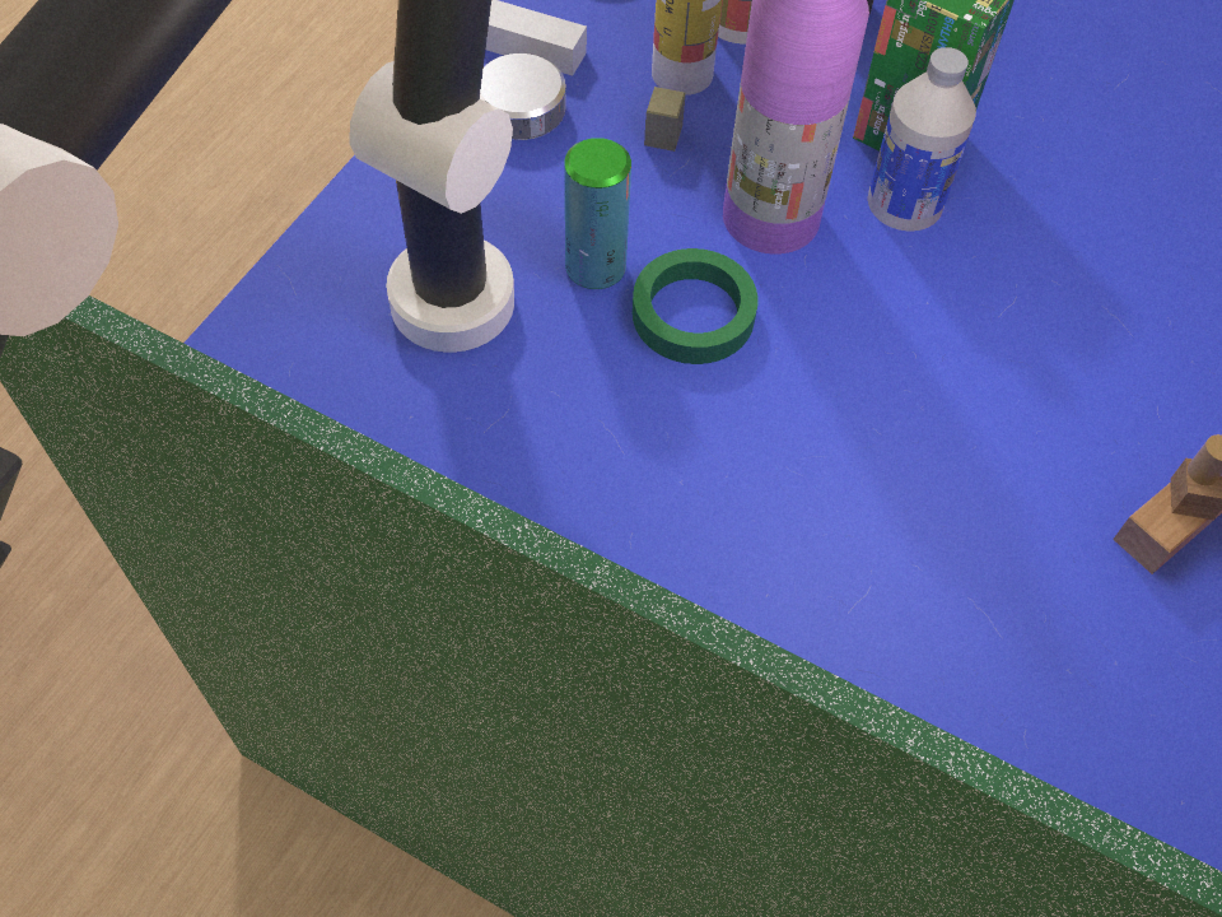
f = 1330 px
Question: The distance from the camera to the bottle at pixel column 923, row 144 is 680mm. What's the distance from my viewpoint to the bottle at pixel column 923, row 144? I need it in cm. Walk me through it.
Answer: Depth ≈ 68.0 cm (from the question)
There's nothing to calculate: the depth is 68.0 cm.
